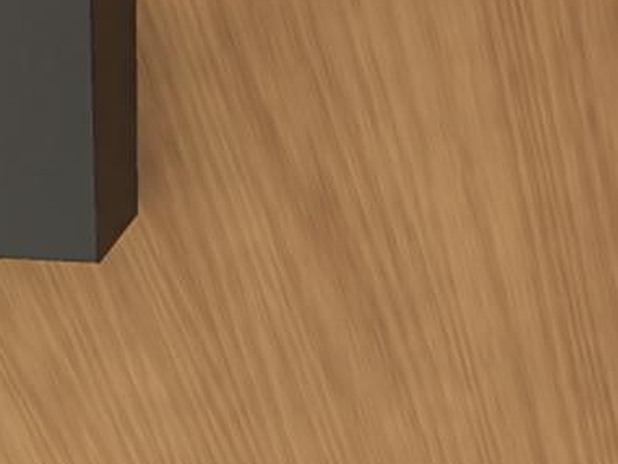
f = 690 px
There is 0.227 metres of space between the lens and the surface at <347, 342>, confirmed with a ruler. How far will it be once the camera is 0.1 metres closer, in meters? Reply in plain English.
That comes to 0.127 metres.
